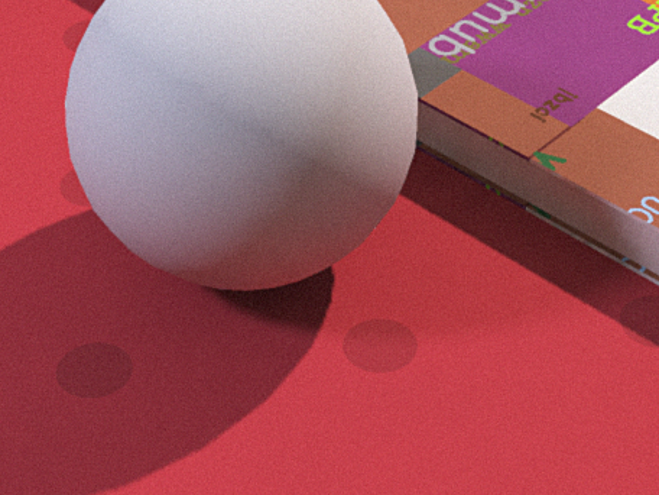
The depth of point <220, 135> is 29.4 cm.
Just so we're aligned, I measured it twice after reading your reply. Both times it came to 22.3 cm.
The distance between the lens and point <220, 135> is 22.3 cm.
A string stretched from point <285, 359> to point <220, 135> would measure 3.9 cm.
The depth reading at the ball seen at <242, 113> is 22.3 cm.
